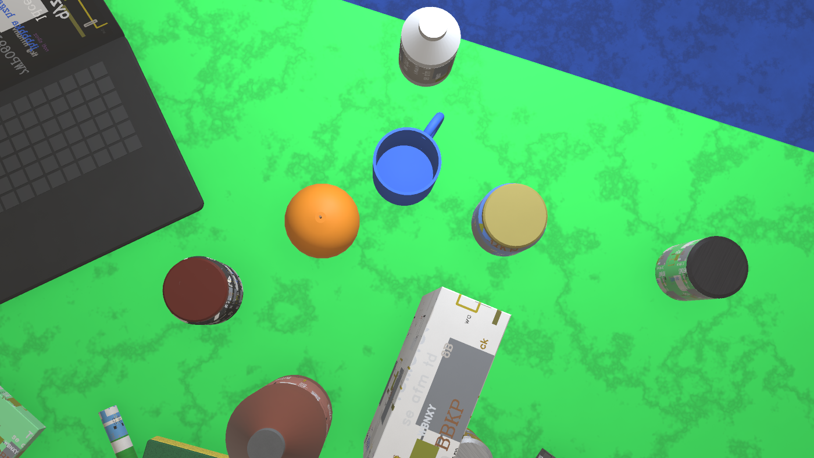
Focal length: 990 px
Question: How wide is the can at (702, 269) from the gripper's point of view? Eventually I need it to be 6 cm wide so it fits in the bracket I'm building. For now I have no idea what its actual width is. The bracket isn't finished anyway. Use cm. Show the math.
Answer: Distance ≈ 103.7 cm
Edges: (699, 238), (703, 299)
Apparent span = sqrt((703 - 699)^2 + (299 - 238)^2) = 61 px
Real span = distance * apparent span / focal length = 103.7 * 61 / 990 = 6.4 cm
